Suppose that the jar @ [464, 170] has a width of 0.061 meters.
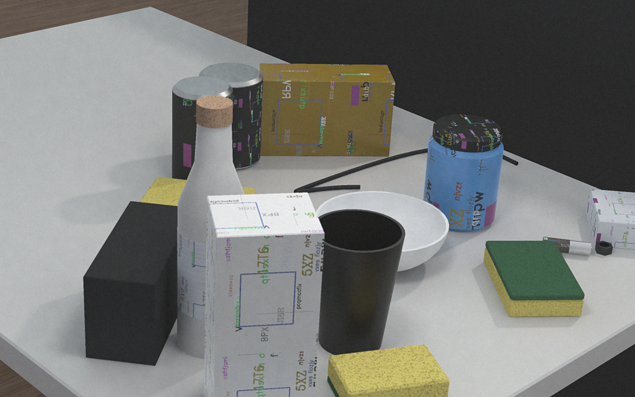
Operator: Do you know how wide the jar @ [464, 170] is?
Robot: 0.061 meters.
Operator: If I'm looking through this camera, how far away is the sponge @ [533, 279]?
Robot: 0.94 meters.
